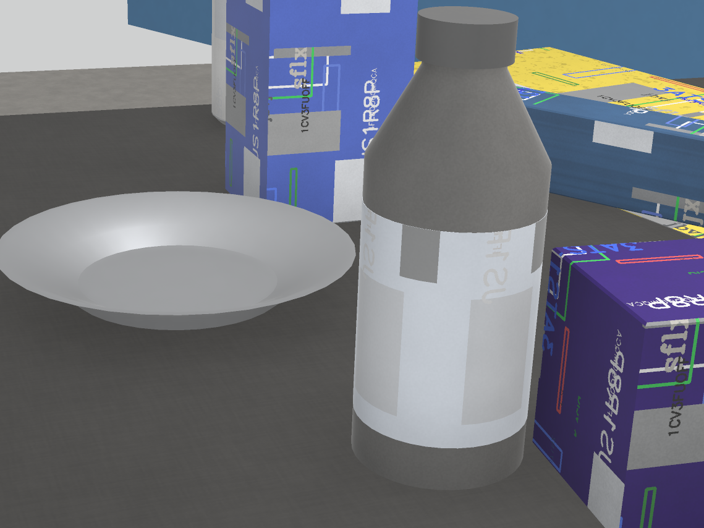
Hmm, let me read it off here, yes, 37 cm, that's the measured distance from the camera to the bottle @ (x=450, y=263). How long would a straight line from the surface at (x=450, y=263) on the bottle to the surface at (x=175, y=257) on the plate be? 21.8 cm
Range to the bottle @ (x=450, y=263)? 37 cm
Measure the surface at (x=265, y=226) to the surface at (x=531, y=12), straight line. 382.5 cm
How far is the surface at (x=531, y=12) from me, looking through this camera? 426.6 cm
